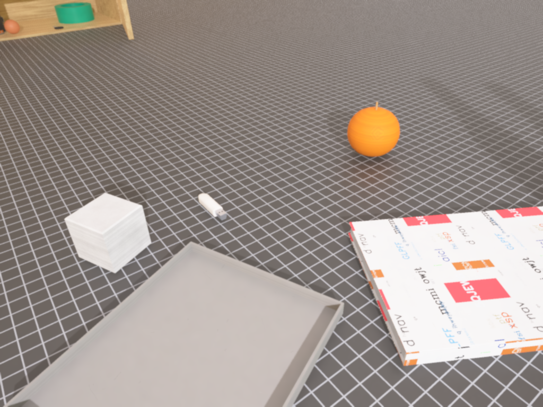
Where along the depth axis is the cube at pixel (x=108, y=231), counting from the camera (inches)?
~14.2in
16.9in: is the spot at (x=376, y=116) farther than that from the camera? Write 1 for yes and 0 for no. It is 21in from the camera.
1
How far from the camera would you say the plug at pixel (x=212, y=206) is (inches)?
~18.1in
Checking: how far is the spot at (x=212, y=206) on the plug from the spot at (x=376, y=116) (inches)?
~9.8in
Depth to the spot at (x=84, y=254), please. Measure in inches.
~15.7in
